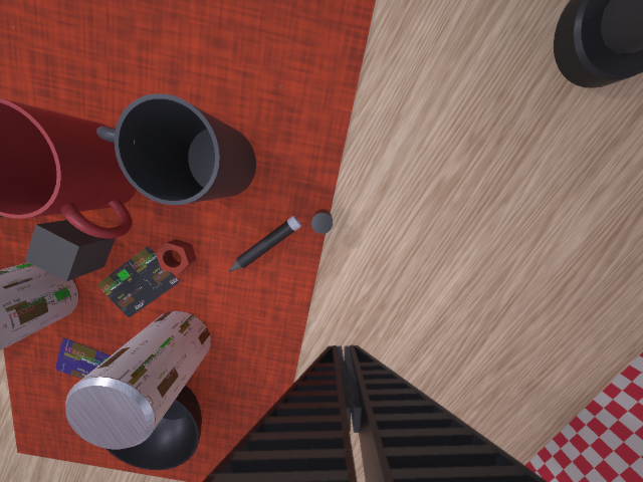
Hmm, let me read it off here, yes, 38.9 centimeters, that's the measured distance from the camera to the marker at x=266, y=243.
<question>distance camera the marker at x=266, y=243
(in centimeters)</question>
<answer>38.9 cm</answer>
